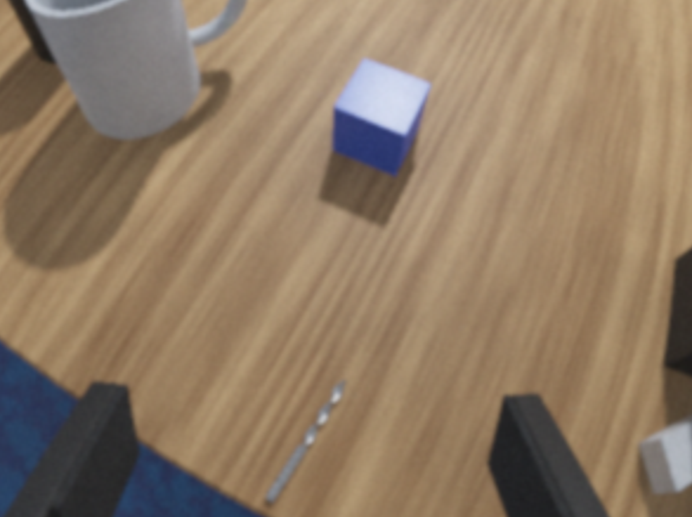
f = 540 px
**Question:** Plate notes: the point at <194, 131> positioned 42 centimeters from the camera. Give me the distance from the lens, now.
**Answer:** 42 centimeters.

